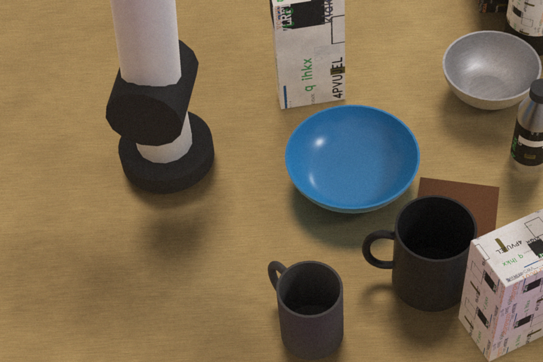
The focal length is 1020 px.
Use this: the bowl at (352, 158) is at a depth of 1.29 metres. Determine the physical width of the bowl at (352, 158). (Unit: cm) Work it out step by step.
Depth ≈ 129.0 cm (as stated)
Endpoints: (285, 158), (419, 158)
Apparent size = 419 - 285 = 134 px
Actual size = depth · apparent size / focal length = 129.0 · 134 / 1020 = 16.9 cm
